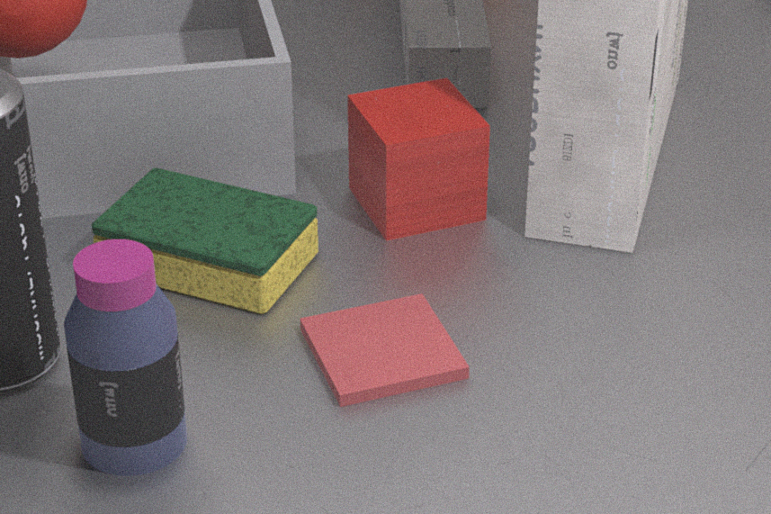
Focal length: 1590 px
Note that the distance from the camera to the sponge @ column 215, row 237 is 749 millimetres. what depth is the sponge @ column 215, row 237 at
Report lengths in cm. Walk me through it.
Distance from the camera ~ 74.9 cm (as stated)
Answer: 74.9 cm
